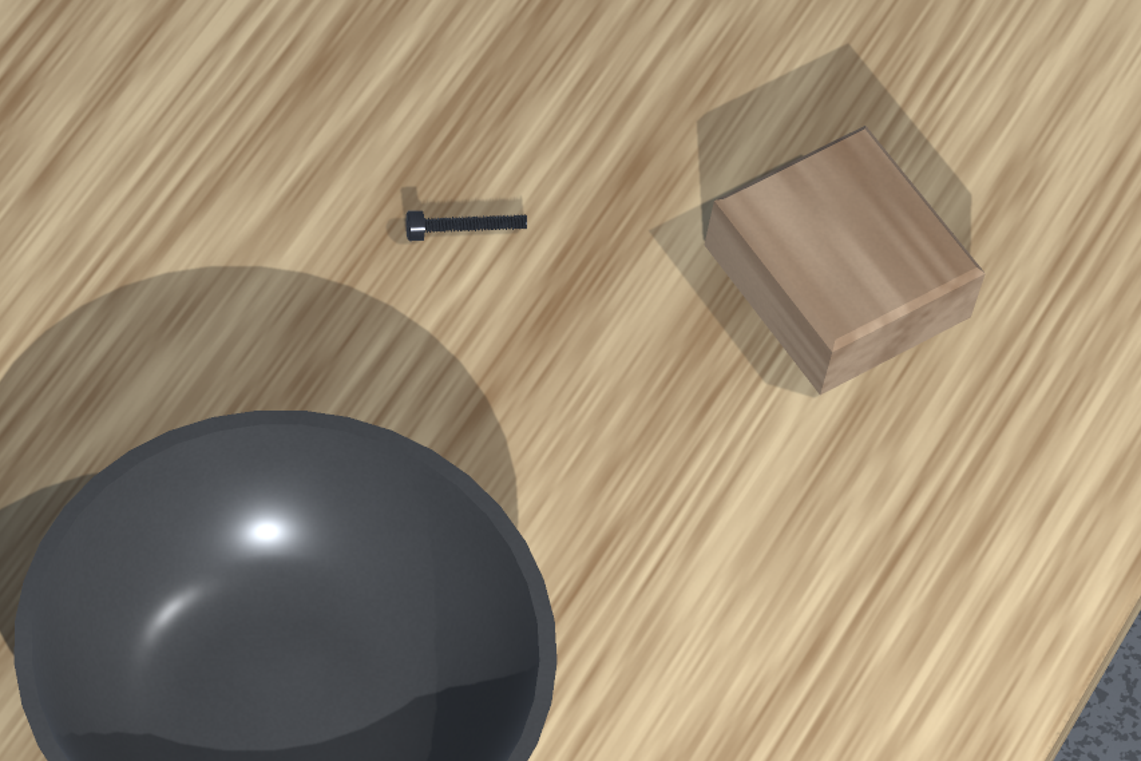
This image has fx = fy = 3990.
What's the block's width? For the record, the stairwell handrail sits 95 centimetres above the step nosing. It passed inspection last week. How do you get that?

Distance from the camera ~ 73.9 cm
Opposite edges: (762, 320), (922, 197)
Apparent size = sqrt((922 - 762)**2 + (320 - 197)**2) = 202 px
Physical size = distance from the camera * apparent size / focal length = 73.9 * 202 / 3990 = 3.7 cm
